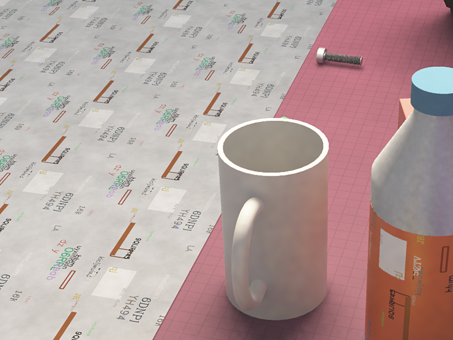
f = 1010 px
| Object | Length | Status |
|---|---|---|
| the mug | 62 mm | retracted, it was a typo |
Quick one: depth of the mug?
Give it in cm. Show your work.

True span ≈ 12.8 cm
Edges: (273, 118), (273, 319)
Apparent span = 319 - 118 = 201 px
Distance = focal length · true span / apparent span = 1010 · 12.8 / 201 = 64.3 cm
